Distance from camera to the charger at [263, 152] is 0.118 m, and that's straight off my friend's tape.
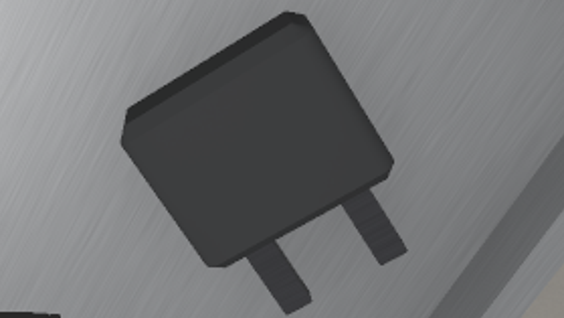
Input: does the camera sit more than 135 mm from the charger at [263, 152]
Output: no
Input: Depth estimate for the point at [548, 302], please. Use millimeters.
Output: 149 mm
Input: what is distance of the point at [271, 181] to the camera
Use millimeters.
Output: 120 mm
